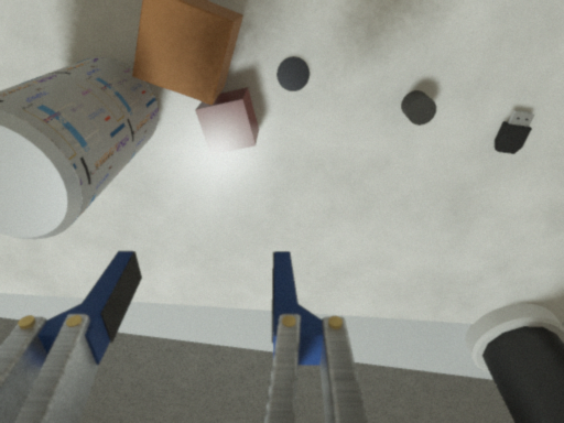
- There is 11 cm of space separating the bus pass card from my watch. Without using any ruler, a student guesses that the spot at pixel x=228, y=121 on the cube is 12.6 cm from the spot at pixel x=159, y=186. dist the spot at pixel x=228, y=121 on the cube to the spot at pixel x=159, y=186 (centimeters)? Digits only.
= 9.9
